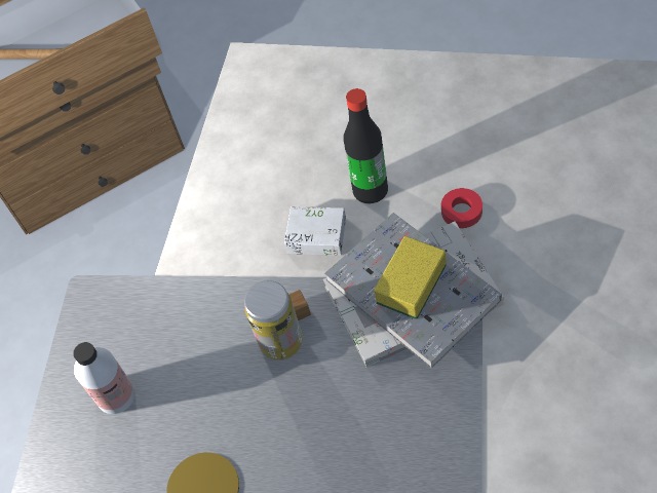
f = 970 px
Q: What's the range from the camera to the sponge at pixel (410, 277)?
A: About 142 centimetres
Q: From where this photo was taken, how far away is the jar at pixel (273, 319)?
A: About 137 centimetres
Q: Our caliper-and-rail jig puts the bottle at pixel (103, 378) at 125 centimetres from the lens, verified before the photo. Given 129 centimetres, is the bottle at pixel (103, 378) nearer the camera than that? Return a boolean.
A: True
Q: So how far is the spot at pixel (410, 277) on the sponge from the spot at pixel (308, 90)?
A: About 46 centimetres
